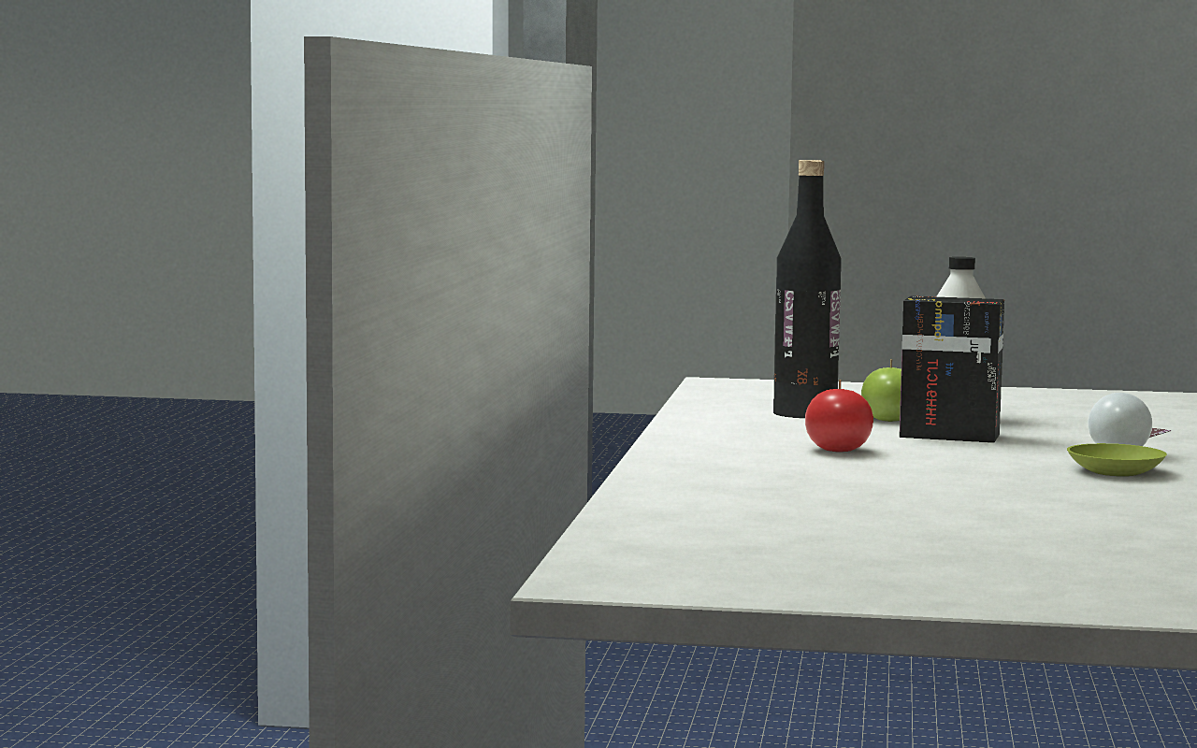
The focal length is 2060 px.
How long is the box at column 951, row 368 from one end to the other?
0.16 meters

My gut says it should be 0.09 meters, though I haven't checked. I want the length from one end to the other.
0.16 meters

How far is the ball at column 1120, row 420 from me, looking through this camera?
2.16 meters

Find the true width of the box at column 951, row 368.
0.11 meters

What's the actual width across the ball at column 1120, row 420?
0.06 meters

